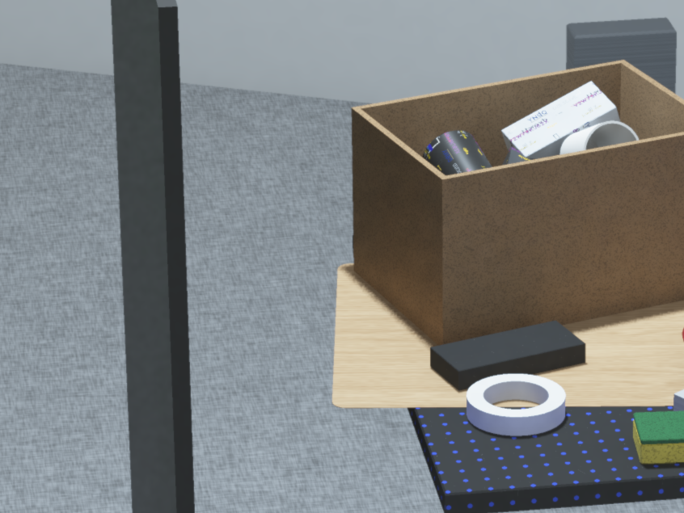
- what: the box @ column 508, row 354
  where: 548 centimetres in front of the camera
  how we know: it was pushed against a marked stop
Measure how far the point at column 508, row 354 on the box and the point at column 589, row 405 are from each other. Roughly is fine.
A string stretched from the point at column 508, row 354 on the box to the point at column 589, row 405 would measure 16 centimetres.
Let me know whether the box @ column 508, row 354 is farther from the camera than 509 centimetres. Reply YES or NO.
YES
